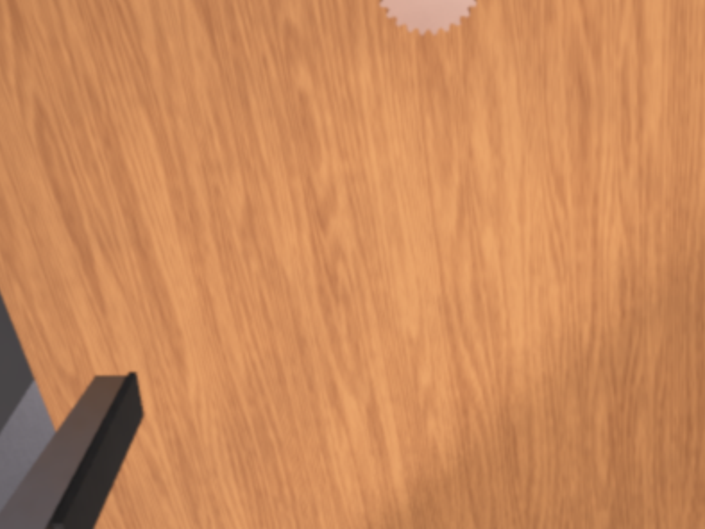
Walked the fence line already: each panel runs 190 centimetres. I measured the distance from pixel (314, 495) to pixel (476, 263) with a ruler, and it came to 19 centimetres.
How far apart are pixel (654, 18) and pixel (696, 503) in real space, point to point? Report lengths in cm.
30.1
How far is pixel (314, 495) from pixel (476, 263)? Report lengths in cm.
19
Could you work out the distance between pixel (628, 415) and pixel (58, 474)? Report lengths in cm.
43.6
